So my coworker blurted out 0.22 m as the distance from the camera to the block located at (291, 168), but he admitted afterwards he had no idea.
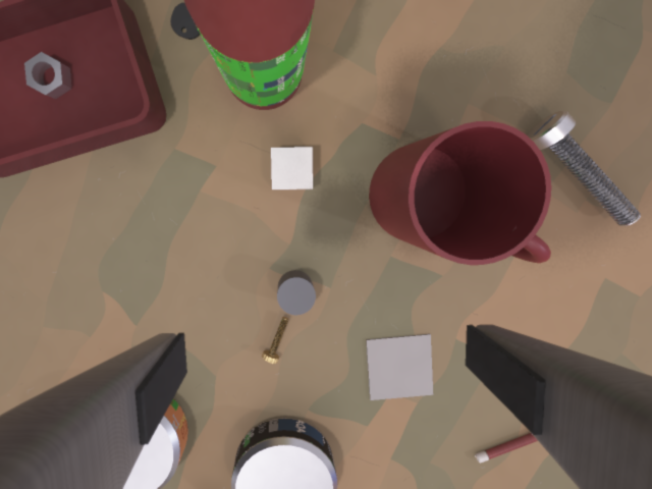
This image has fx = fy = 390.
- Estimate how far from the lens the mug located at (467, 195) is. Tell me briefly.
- The depth of the mug located at (467, 195) is 0.32 m.
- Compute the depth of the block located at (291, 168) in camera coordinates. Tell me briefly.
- Along the camera's viewing axis, the block located at (291, 168) is 0.28 m out.
